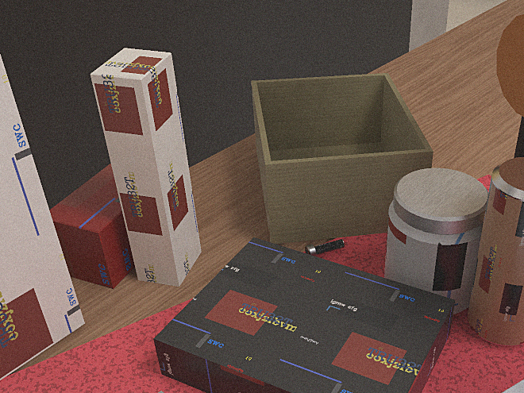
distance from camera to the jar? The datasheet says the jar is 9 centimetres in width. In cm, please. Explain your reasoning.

Actual size = 9.0 cm (your figure)
Endpoints: (387, 230), (479, 246)
Size in the image = √((479 - 387)² + (246 - 230)²) = 93 px
Focal length ≈ 660 px
Depth = focal length · actual size / size in the image = 660 · 9.0 / 93 = 63.9 cm
